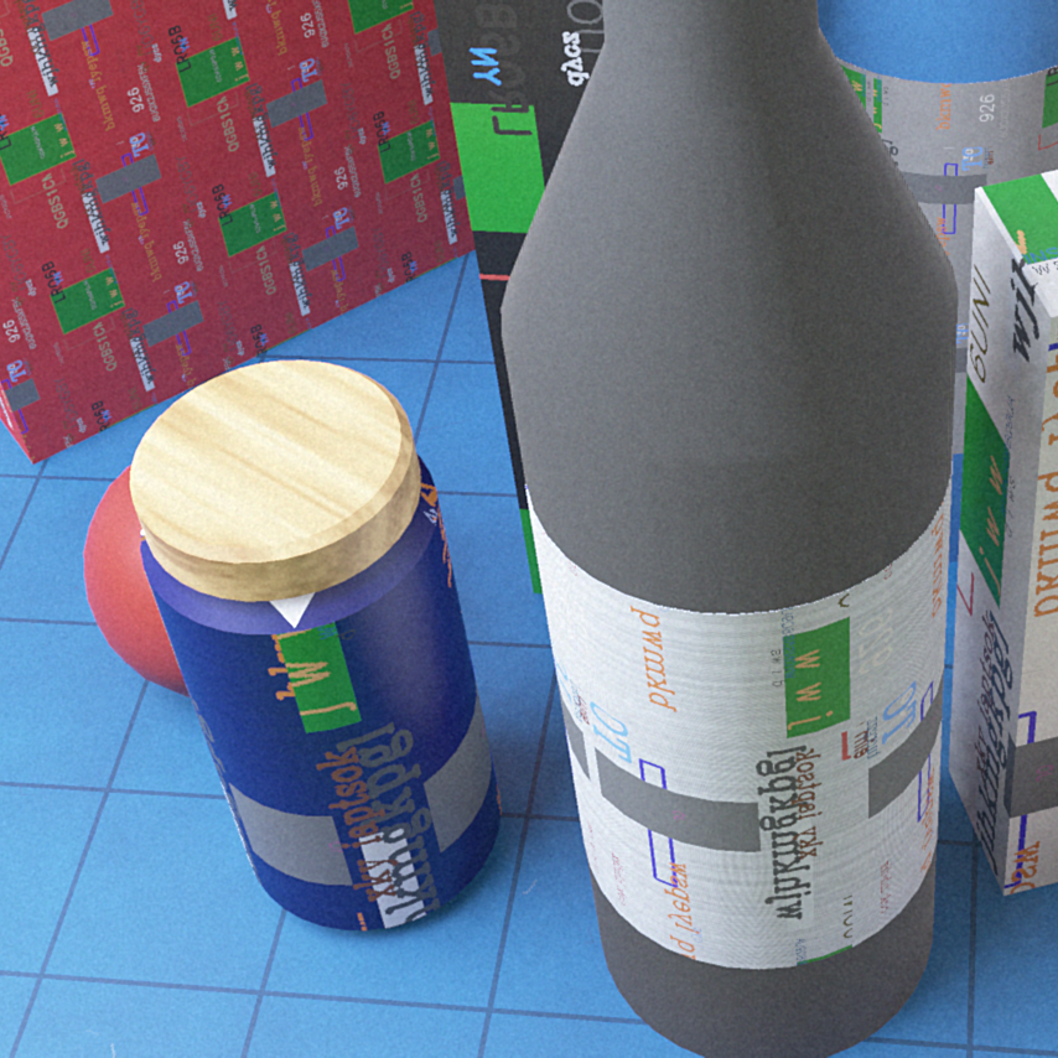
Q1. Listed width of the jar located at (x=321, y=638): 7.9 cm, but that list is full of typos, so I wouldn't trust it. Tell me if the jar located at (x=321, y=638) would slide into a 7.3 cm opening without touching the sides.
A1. yep

